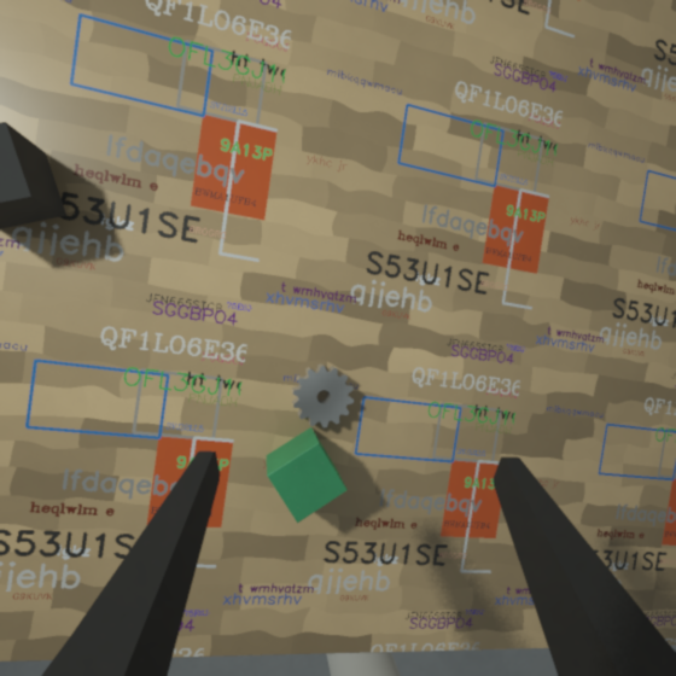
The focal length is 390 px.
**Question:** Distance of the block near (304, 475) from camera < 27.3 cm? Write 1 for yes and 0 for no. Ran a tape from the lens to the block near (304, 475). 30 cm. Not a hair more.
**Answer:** 0

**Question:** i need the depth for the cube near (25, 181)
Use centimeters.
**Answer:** 25.2

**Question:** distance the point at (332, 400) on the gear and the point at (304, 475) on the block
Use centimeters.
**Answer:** 6.6

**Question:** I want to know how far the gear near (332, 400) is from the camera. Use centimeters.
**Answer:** 33.4

